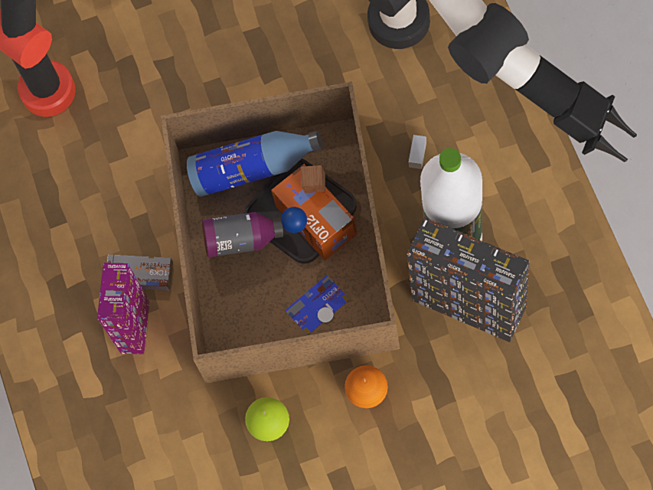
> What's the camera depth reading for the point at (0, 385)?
approx. 11.4 ft
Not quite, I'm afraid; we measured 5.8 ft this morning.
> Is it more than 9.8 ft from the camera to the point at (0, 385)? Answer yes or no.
no
